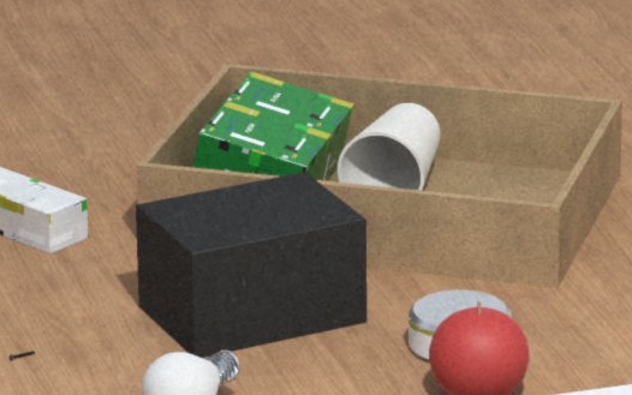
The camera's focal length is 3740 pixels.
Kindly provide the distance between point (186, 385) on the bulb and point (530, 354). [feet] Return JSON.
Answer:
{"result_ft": 1}
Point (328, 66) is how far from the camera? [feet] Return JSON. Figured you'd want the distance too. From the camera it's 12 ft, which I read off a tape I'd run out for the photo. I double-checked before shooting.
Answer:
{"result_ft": 12}
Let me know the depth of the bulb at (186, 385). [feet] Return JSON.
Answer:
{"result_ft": 9.5}
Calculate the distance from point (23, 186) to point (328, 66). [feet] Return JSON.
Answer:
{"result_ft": 1.6}
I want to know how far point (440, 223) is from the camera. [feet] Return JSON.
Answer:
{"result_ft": 10.4}
